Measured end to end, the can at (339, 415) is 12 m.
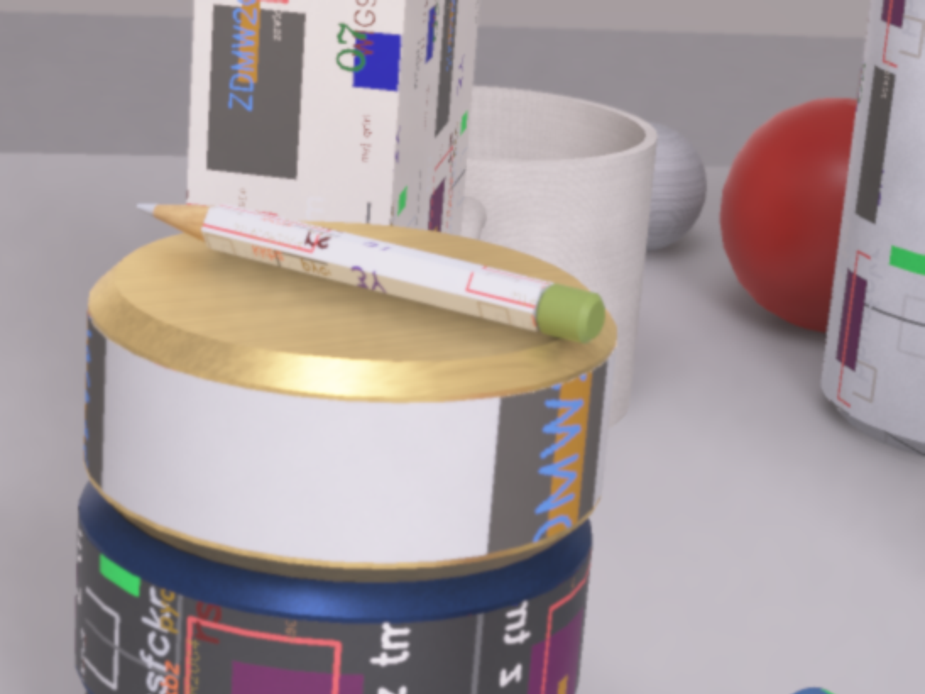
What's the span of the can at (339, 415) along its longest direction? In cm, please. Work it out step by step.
12 m can't be right, so I'll go by the picture.
Depth ~ 38.4 cm
Opposite edges: (86, 378), (603, 470)
Apparent span = sqrt((603 - 86)**2 + (470 - 378)**2) = 525 px
Focal length ~ 2450 px
Physical span = depth * apparent span / focal length = 38.4 * 525 / 2450 = 8.2 cm
